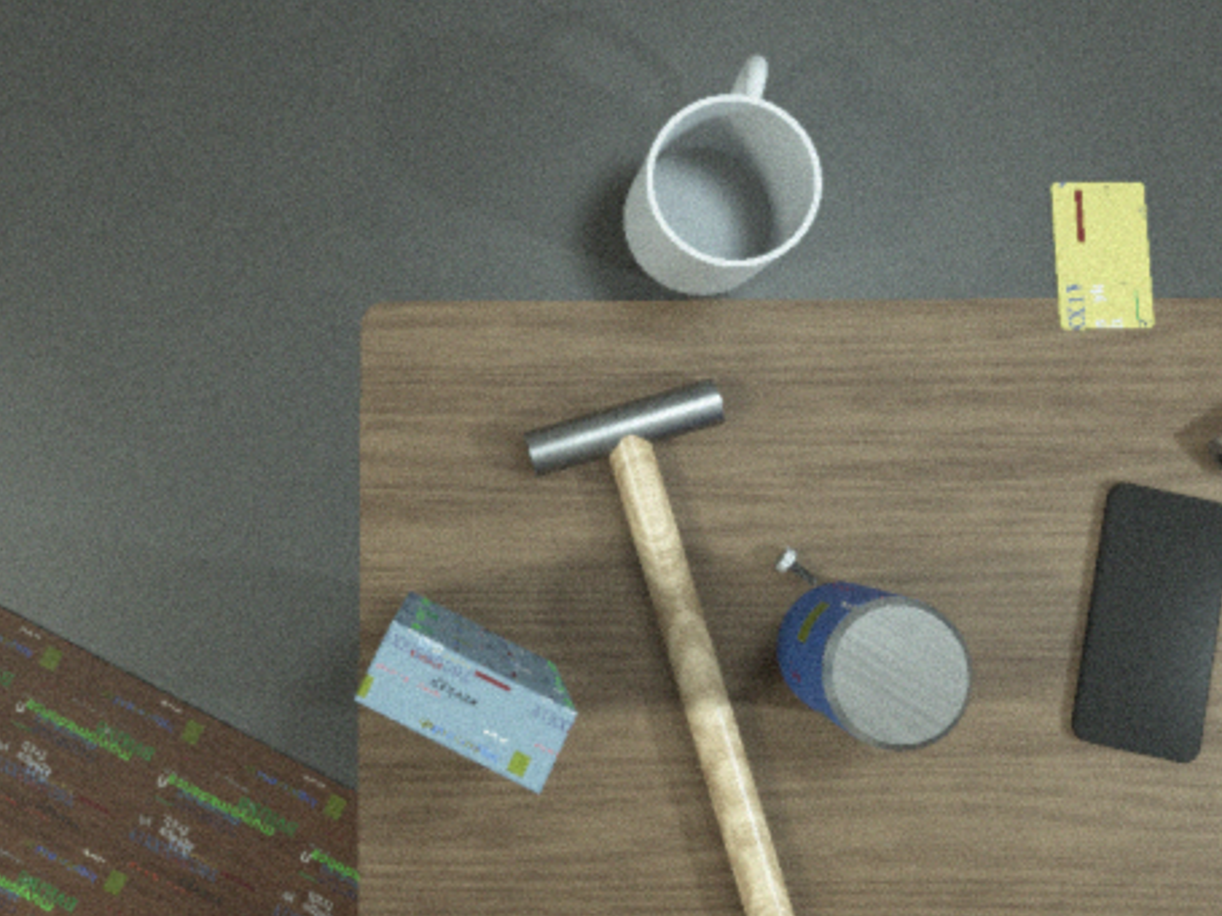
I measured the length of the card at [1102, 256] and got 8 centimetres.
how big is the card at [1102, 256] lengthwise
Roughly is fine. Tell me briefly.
The span of the card at [1102, 256] along its longest direction is 8 centimetres.
